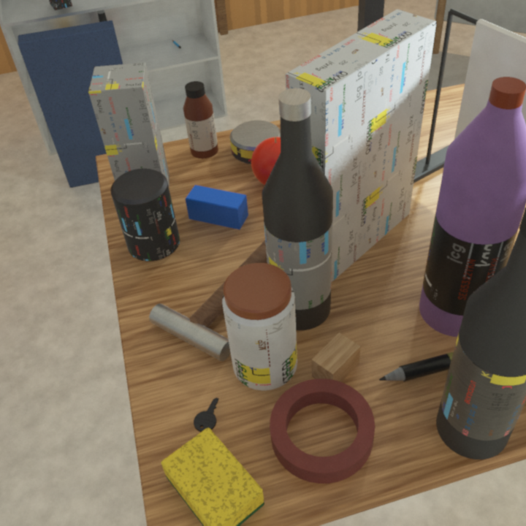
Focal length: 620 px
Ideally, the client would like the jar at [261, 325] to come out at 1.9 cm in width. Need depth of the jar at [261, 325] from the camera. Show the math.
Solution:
Real span ≈ 7.1 cm
Edges: (227, 327), (295, 325)
Span in the image = sqrt((295 - 227)^2 + (327 - 325)^2) = 68 px
Depth = focal length * real span / span in the image = 620 * 7.1 / 68 = 64.7 cm
